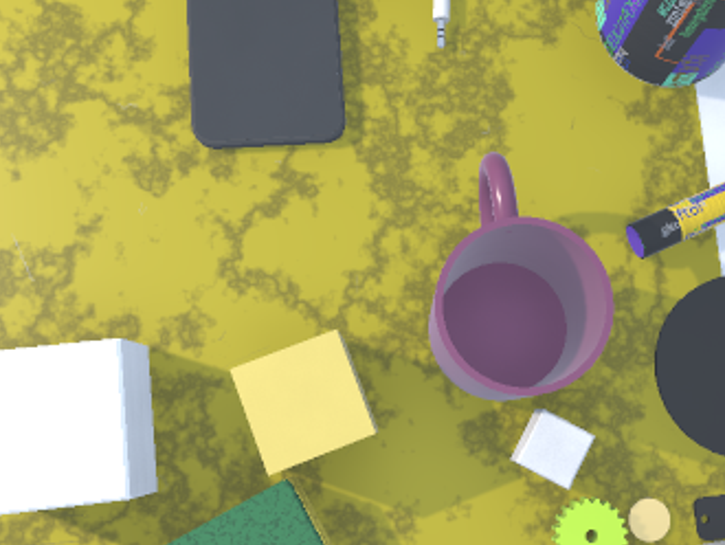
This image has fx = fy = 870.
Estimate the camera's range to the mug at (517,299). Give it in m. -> 0.41 m.
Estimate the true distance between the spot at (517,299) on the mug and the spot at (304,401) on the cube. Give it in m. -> 0.114 m.
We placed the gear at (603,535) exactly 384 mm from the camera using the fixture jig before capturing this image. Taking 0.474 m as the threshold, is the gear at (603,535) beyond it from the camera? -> Nope.
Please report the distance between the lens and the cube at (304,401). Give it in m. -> 0.365 m.
